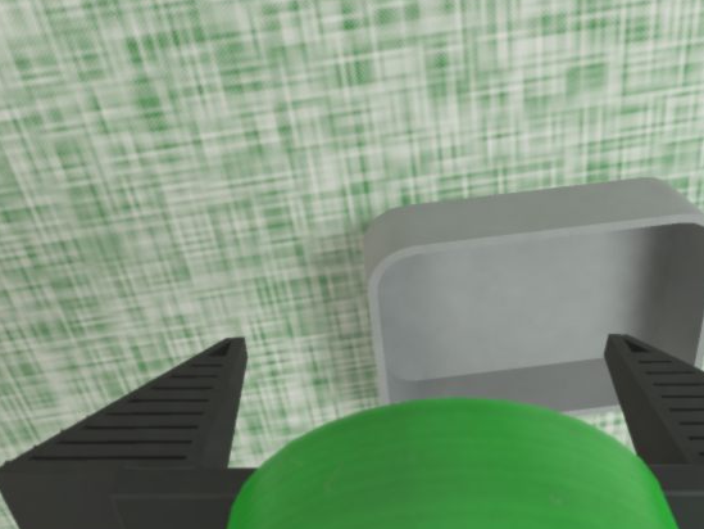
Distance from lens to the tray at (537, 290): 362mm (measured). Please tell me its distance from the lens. 362mm.
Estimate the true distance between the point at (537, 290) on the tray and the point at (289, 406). About 165mm.
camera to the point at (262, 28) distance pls About 290mm.
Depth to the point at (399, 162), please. About 324mm.
